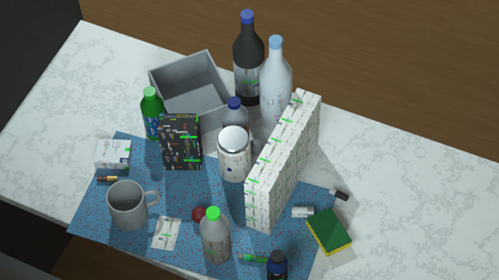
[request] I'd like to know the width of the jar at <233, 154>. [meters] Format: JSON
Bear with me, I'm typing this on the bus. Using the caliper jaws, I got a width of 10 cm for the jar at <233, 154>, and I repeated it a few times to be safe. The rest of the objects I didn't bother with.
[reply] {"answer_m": 0.1}
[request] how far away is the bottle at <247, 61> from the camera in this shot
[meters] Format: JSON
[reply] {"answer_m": 2.85}
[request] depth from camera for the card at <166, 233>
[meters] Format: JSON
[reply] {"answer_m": 2.83}
